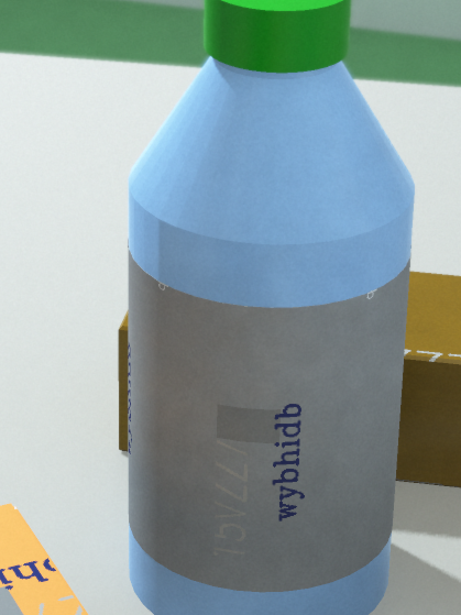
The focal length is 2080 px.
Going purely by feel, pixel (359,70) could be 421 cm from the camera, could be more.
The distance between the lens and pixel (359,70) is 308.1 cm.
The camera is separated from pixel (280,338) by 42.4 cm.
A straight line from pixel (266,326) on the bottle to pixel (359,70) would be 268.8 cm long.
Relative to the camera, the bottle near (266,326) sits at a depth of 42.3 cm.
